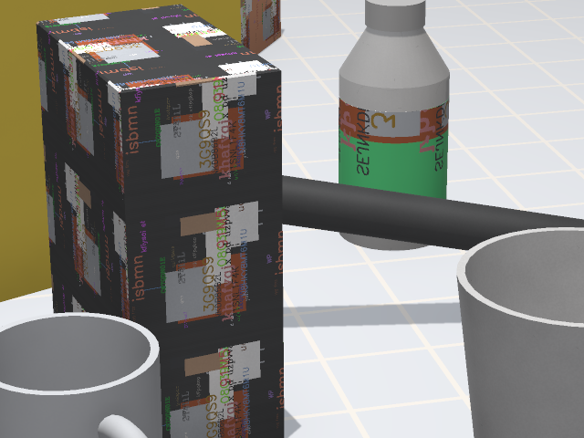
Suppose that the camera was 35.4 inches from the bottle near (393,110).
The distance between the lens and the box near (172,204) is 27 inches.
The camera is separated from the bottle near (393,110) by 35.4 inches.
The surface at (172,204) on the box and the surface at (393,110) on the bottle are 9.4 inches apart.
